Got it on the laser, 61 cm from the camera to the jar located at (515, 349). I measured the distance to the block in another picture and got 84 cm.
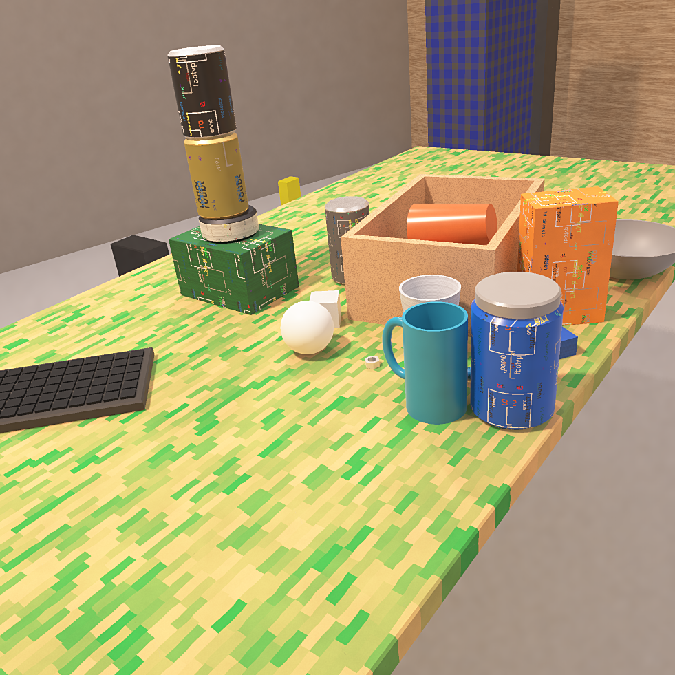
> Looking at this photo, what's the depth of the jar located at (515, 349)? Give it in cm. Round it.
Along the camera's viewing axis, the jar located at (515, 349) is 61 cm out.
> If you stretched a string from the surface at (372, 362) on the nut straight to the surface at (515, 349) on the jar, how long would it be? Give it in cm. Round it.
The straight-line distance between the surface at (372, 362) on the nut and the surface at (515, 349) on the jar is 22 cm.
